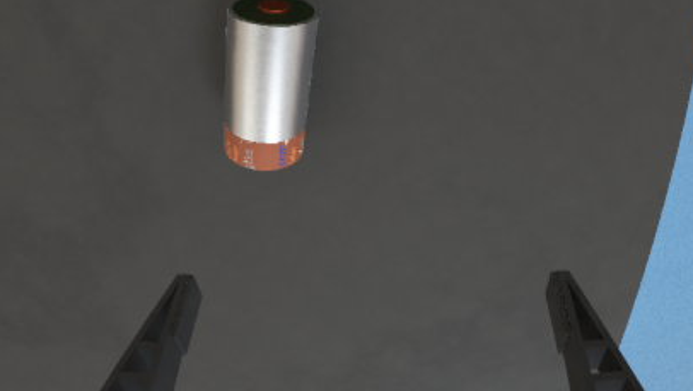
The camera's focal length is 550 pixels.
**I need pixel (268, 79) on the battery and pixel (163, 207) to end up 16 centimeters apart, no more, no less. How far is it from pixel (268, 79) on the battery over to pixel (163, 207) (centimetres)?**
11.6

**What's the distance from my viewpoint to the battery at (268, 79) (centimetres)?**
18.8

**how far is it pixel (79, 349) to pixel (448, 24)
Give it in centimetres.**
33.4

